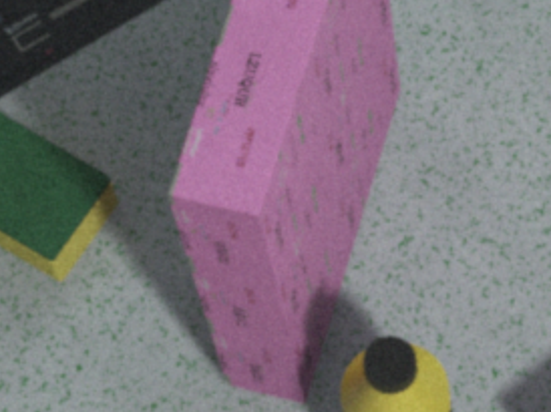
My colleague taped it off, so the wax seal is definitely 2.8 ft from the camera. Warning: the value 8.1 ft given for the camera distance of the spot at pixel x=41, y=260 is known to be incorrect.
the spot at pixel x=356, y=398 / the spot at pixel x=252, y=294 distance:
0.3 ft
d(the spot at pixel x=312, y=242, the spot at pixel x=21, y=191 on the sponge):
0.7 ft
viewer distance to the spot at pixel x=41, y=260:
6 ft
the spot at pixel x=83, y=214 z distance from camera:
6 ft
